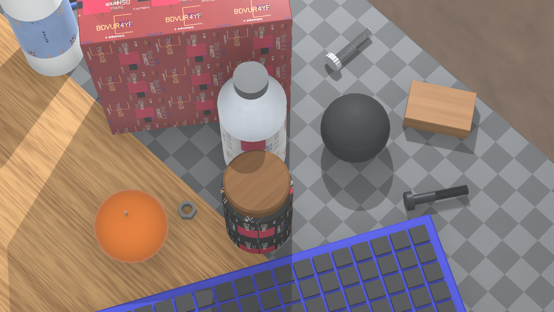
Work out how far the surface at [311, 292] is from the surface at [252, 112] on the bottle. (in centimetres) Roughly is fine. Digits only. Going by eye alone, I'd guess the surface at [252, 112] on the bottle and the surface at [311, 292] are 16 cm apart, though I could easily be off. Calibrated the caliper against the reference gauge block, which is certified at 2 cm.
18

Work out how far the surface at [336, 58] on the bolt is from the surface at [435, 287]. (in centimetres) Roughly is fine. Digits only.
25

